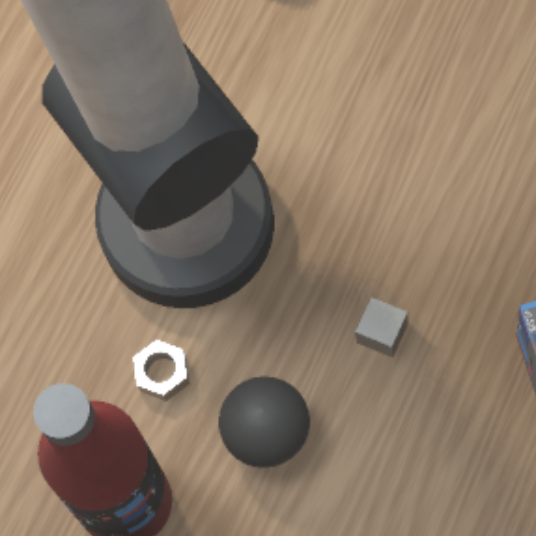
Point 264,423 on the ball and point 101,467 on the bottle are 15 centimetres apart.
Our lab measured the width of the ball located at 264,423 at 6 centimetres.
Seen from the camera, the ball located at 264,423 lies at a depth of 137 centimetres.
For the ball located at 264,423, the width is 6 centimetres.
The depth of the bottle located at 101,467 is 125 centimetres.
